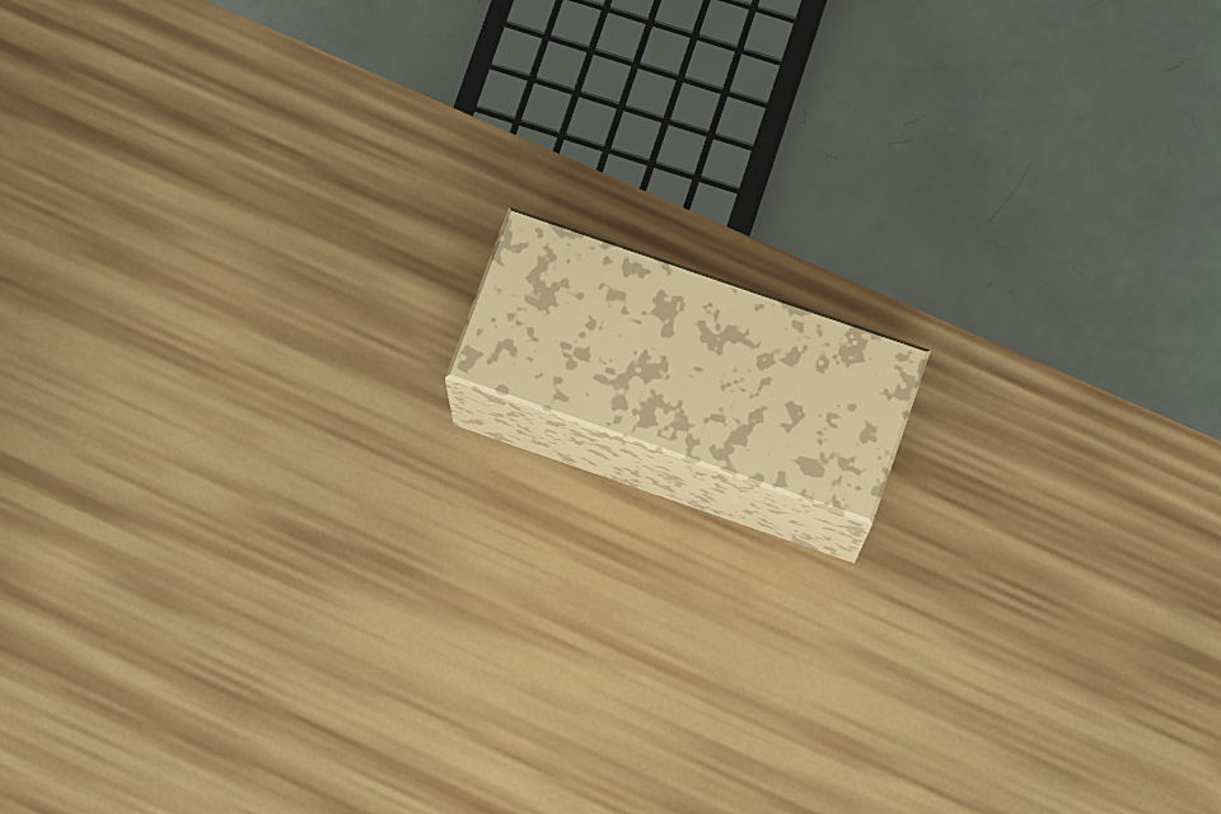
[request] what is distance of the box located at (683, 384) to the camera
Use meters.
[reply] That's 0.583m.
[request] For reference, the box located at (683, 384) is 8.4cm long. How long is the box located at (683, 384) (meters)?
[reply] It's 0.084m long.
